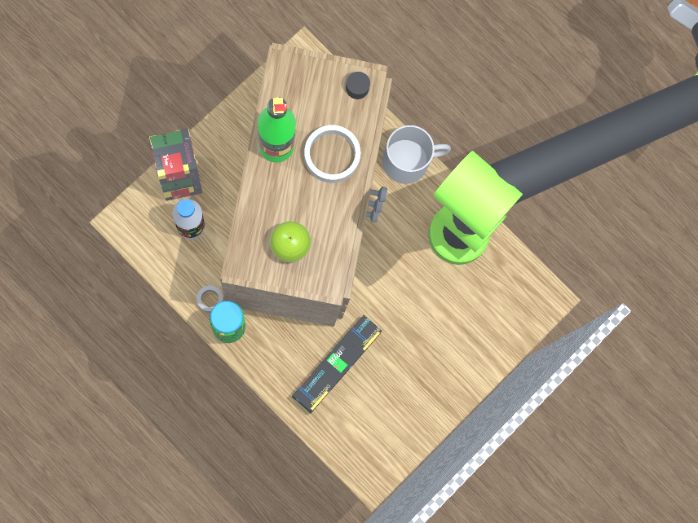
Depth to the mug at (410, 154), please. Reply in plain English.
The mug at (410, 154) has a depth from the camera of 8.5 ft.
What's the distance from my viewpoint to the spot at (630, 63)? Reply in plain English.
The camera sees the spot at (630, 63) at a depth of 11.4 ft.
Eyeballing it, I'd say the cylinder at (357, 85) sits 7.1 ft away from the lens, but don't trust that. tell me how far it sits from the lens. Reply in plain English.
Along the camera's viewing axis, the cylinder at (357, 85) is 7.5 ft out.
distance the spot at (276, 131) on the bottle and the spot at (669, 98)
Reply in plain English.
The 3D distance between the spot at (276, 131) on the bottle and the spot at (669, 98) comes to 2 ft.
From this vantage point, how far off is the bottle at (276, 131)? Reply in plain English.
The z-distance from the camera to the bottle at (276, 131) is 7 ft.
